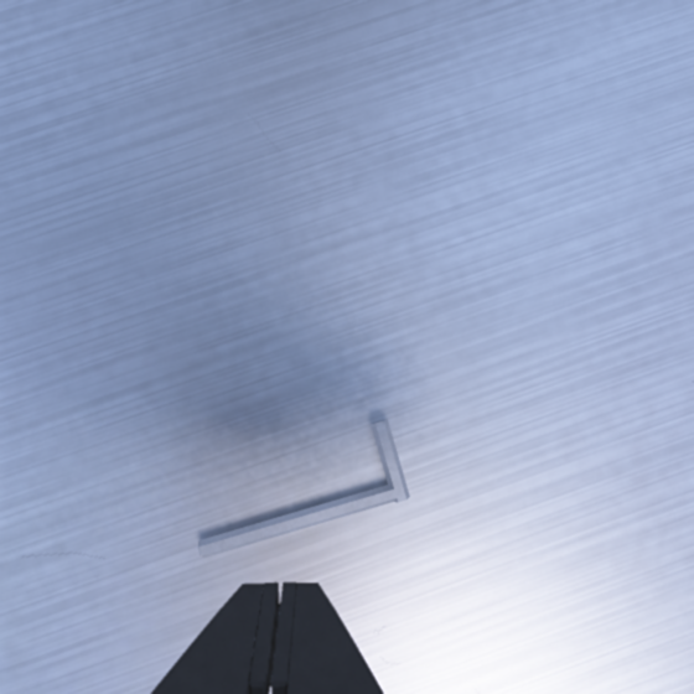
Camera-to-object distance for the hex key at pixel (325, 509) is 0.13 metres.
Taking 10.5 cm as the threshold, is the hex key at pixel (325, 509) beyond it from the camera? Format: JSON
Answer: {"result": true}
